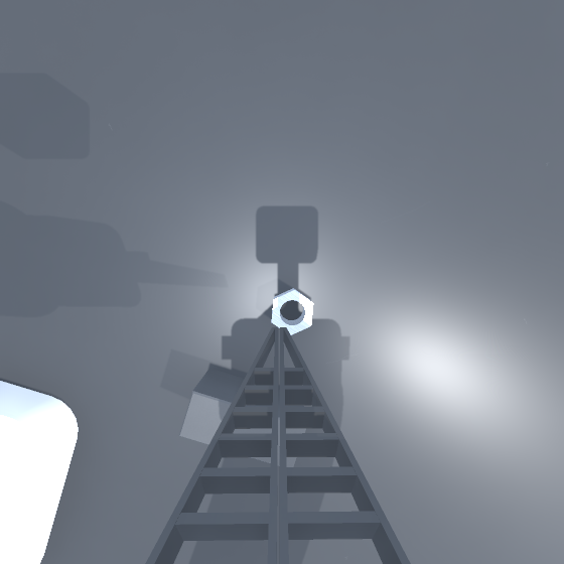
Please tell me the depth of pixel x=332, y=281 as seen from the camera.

I'd say 147 mm.

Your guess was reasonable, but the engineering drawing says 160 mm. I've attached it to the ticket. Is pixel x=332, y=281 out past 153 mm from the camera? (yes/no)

Yes

